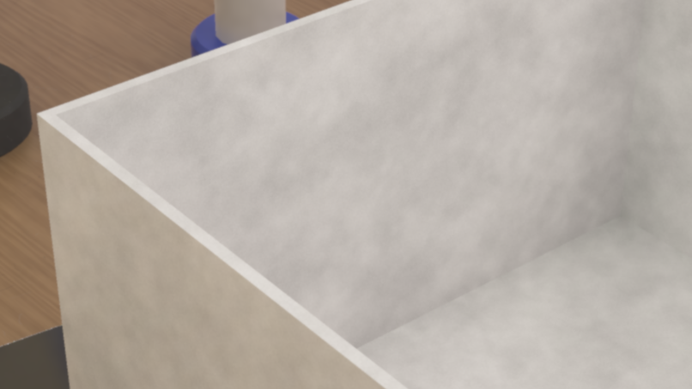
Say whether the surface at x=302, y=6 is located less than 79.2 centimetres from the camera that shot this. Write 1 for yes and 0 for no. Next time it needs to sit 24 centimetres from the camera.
0

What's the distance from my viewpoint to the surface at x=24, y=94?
111.7 centimetres

